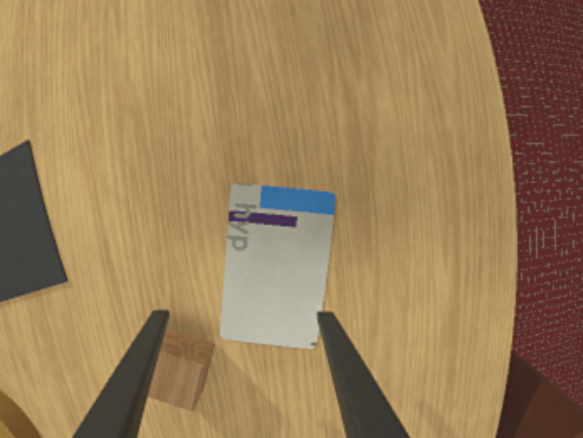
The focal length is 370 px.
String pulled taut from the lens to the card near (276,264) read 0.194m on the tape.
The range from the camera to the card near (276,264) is 0.194m.
